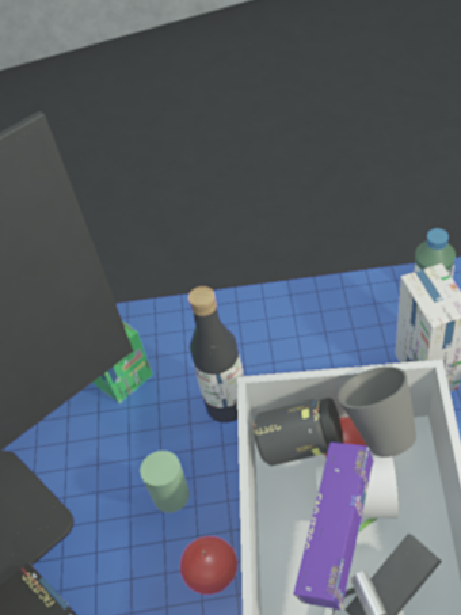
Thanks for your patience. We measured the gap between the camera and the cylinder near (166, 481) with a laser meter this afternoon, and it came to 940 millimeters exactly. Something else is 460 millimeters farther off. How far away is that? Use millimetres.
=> That would be 1400 millimeters.
